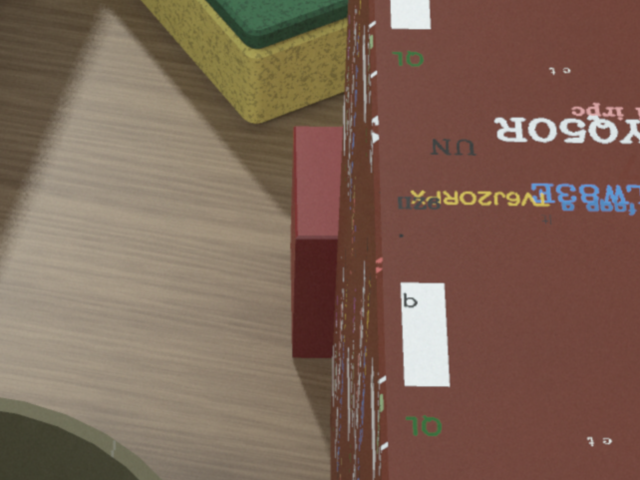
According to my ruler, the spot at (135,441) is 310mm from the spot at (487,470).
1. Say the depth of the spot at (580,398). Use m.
approx. 0.421 m
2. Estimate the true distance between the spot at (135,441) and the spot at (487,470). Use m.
0.31 m
